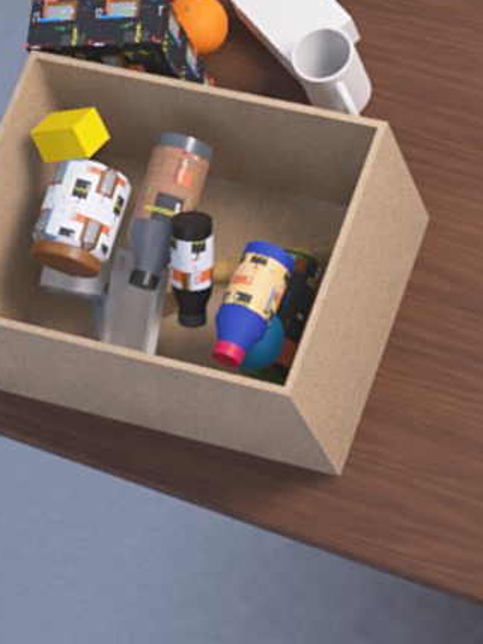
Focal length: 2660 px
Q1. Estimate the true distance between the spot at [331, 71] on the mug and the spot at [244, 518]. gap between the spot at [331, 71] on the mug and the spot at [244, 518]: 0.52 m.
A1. 0.52 m

